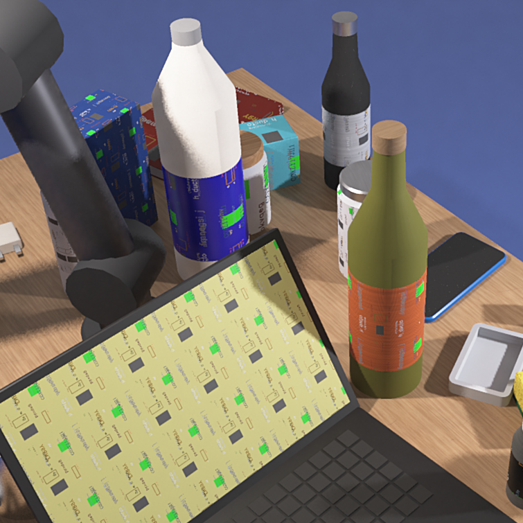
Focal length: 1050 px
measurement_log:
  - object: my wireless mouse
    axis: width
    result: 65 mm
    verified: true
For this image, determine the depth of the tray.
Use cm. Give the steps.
Physical span ≈ 6.1 cm
Edge pixels: (460, 352), (515, 374)
Apparent span = √((515 - 460)² + (374 - 352)²) = 59 px
Distance from the camera = focal length · physical span / apparent span = 1050 · 6.1 / 59 = 108.6 cm
